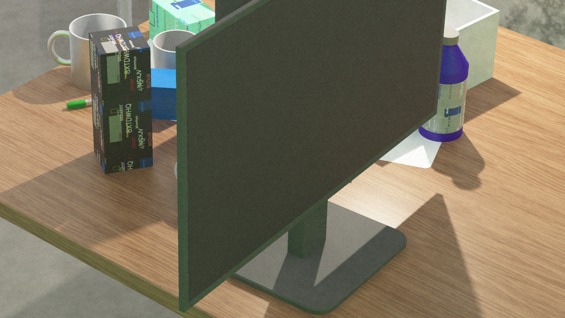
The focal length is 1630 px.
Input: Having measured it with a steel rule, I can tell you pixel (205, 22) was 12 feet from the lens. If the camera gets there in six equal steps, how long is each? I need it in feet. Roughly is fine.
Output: 2 feet.
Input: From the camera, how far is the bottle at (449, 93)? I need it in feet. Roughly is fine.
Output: ~11 feet.
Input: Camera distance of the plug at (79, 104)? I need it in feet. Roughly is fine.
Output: ~12 feet.
